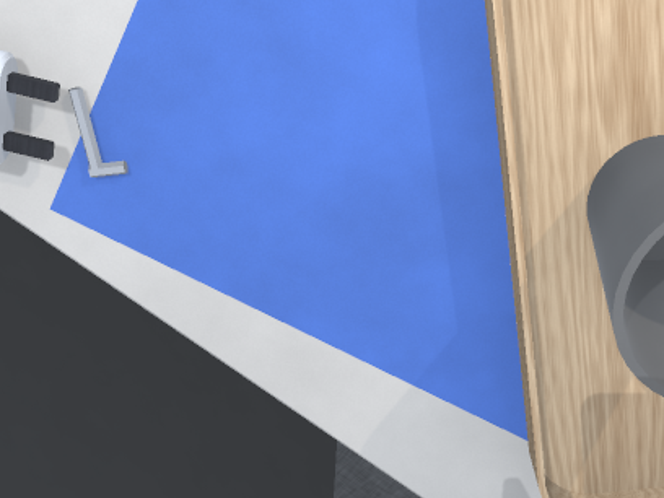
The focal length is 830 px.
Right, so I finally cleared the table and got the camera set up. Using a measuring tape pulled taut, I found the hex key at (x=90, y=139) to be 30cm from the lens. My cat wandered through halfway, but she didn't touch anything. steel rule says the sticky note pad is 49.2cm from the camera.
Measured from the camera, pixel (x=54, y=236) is 32.2cm away.
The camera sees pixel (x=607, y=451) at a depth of 35cm.
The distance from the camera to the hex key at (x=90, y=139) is 30cm.
